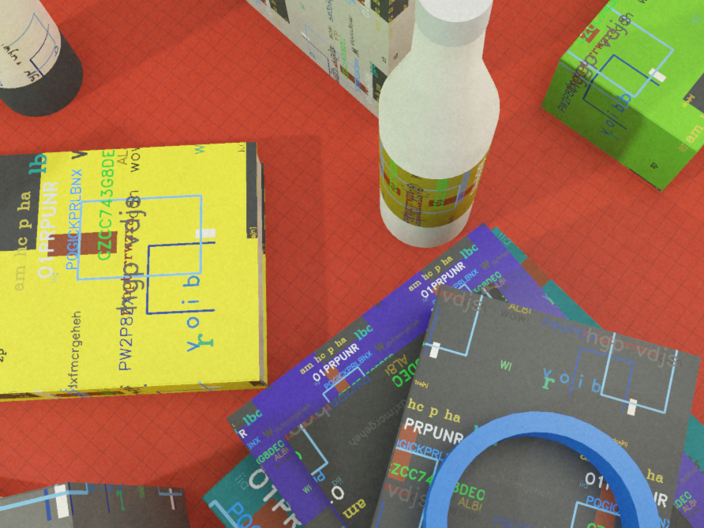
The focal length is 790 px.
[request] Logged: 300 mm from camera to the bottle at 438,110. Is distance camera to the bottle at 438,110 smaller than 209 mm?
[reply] no
